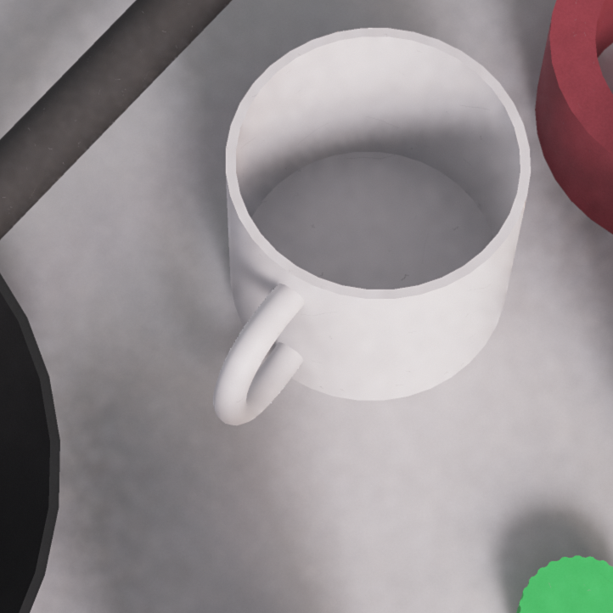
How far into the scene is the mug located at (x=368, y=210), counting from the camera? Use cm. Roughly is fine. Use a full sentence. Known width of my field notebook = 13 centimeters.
Measured from the camera, the mug located at (x=368, y=210) is 79 centimeters away.
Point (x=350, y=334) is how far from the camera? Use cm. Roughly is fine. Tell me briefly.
The depth at point (x=350, y=334) is 72 centimeters.
